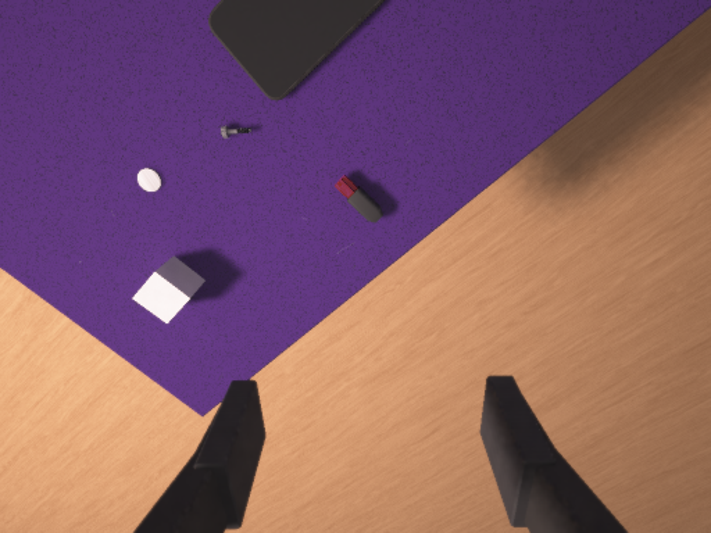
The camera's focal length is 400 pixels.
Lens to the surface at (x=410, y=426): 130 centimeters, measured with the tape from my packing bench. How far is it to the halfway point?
It works out to 65 centimeters.
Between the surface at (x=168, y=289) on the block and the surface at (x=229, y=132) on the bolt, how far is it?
I get 13.9 centimeters.
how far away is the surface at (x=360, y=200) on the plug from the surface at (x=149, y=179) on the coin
It comes to 17.6 centimeters.
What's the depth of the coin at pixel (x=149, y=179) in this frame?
33.4 centimeters.
